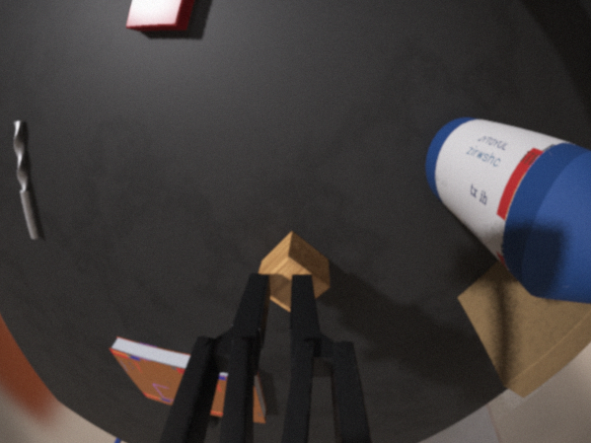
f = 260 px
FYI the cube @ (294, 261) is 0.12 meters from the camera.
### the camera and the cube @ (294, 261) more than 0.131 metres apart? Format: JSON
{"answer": false}

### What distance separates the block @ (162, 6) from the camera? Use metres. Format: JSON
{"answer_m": 0.083}

